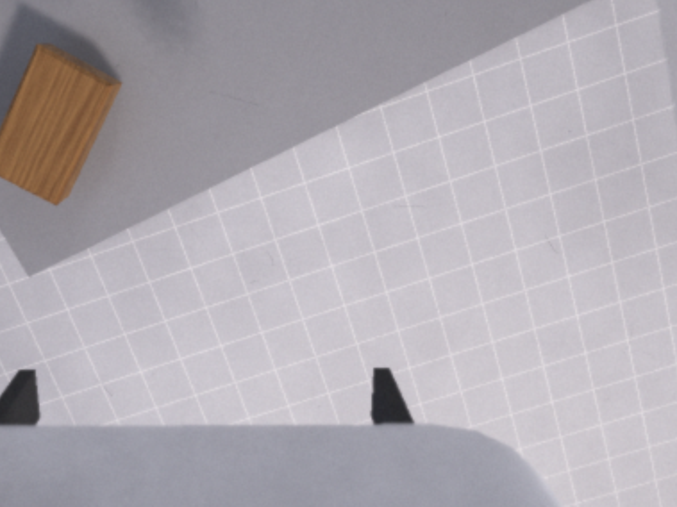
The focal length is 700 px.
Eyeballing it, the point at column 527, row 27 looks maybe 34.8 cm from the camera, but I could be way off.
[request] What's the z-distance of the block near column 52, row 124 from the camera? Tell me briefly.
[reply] The block near column 52, row 124 sits about 22.9 cm away.
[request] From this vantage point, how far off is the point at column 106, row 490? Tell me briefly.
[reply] I'd estimate 7.4 cm.
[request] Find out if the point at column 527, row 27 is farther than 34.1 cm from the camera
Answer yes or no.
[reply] No
